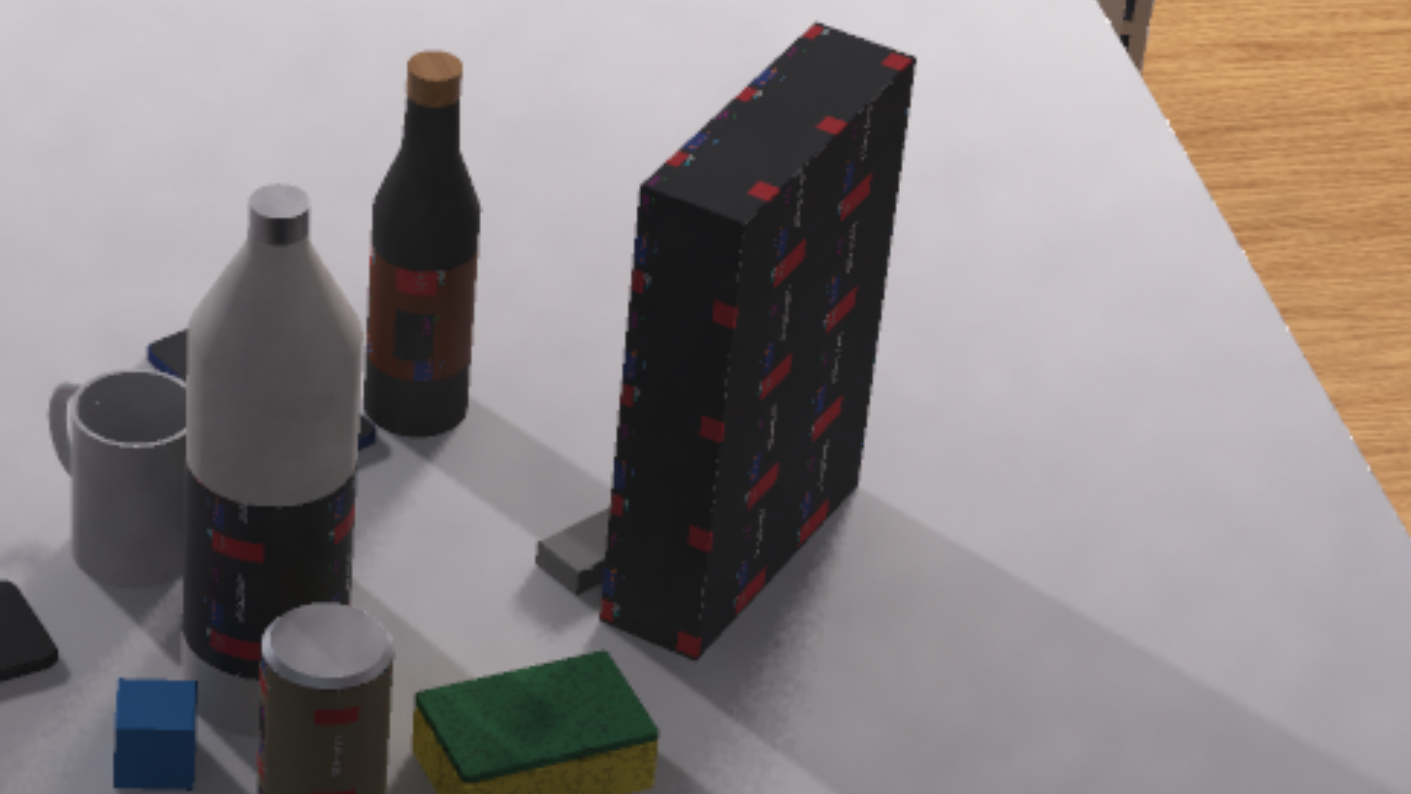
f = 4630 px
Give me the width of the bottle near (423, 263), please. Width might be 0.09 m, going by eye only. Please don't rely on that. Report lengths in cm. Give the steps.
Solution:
Distance ≈ 255.7 cm
Edges: (373, 240), (478, 245)
Apparent span = √((478 - 373)² + (245 - 240)²) = 105 px
True span = distance × apparent span / focal length = 255.7 × 105 / 4630 = 5.8 cm
